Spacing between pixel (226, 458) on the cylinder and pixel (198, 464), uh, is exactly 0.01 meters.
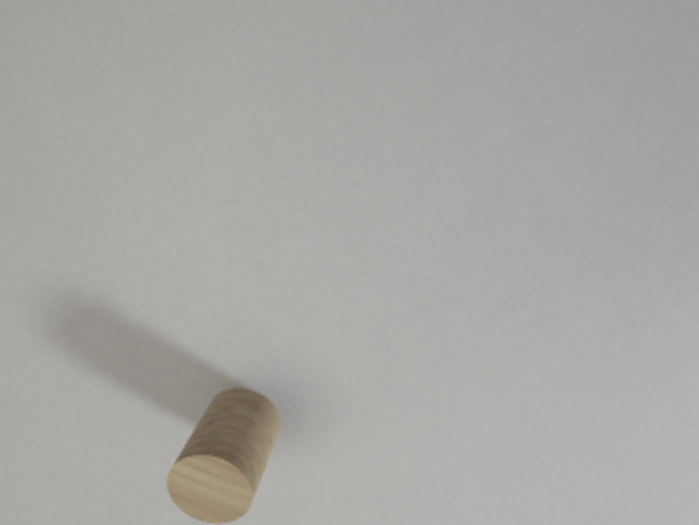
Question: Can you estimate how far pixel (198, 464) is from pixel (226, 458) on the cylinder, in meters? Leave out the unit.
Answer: 0.01

